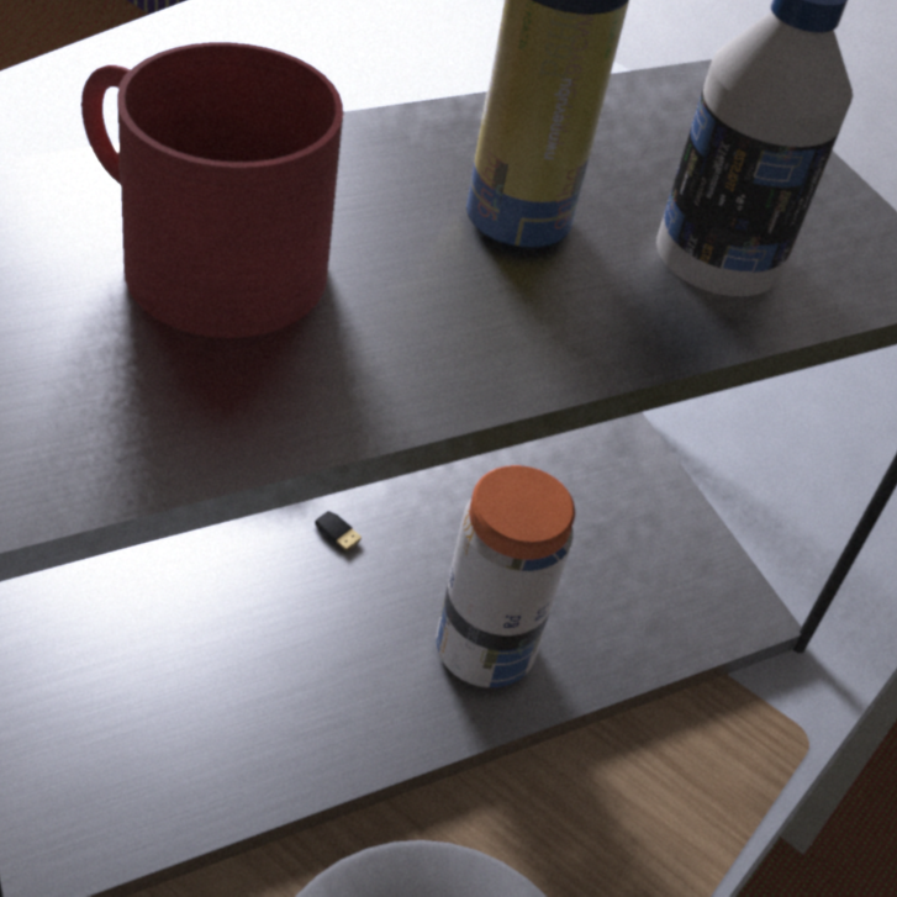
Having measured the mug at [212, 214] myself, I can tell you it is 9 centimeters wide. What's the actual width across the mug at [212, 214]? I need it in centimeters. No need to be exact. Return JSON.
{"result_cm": 9}
